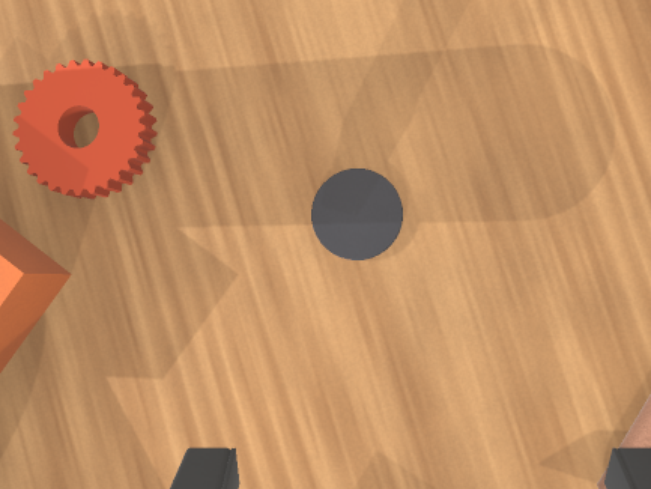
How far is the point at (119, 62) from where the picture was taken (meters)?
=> 0.19 m
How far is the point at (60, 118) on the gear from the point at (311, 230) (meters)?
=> 0.073 m
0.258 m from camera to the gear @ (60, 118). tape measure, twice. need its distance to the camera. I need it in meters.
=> 0.258 m
